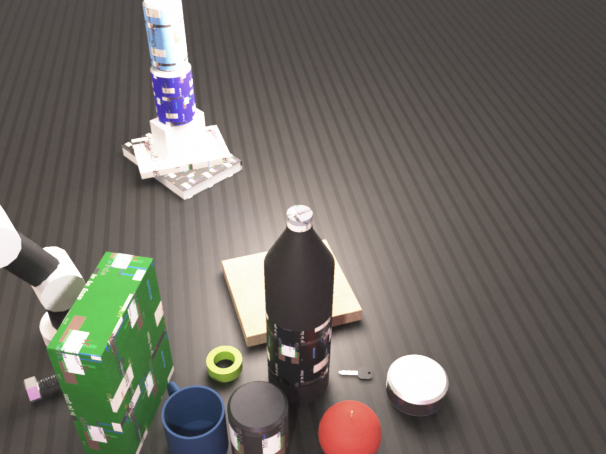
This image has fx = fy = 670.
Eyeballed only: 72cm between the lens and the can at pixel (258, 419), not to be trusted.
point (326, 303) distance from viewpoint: 83.4cm
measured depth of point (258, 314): 103.8cm
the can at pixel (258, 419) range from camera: 79.6cm
